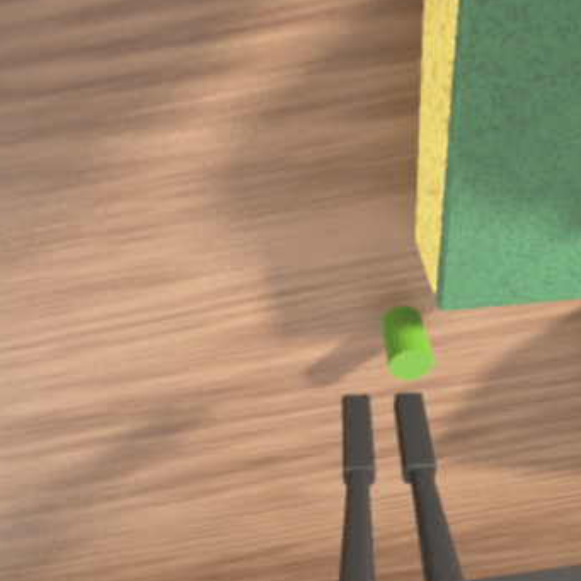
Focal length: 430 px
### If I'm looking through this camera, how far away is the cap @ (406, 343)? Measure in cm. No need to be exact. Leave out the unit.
17

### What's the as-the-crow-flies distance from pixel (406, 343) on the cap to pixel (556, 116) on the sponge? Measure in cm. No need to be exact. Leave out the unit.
10

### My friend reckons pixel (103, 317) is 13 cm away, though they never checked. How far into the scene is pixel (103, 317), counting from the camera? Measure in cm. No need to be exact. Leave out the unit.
19

